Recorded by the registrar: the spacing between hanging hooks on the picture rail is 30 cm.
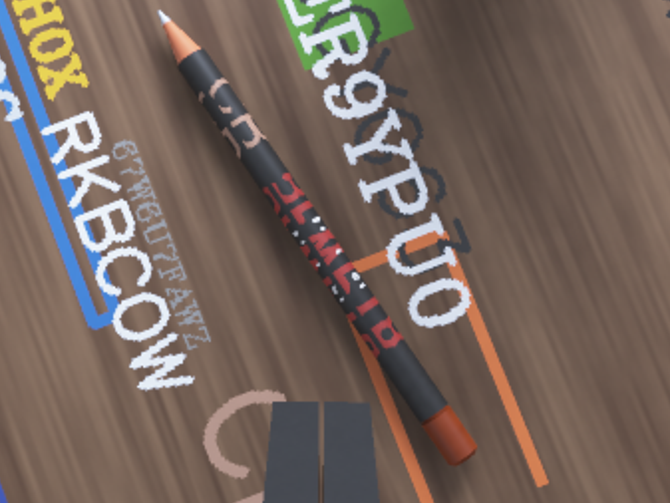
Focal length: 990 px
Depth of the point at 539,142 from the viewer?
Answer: 27 cm
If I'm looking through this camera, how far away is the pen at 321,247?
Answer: 25 cm
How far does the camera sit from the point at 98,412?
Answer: 25 cm
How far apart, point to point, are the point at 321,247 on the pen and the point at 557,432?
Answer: 8 cm
